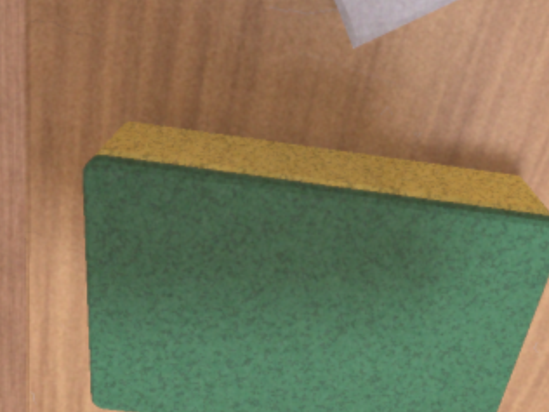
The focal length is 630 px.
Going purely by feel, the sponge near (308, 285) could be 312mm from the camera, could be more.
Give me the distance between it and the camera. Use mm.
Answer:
The sponge near (308, 285) sits 142mm from the camera.
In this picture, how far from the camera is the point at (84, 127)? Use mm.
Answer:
The camera is separated from the point at (84, 127) by 165mm.
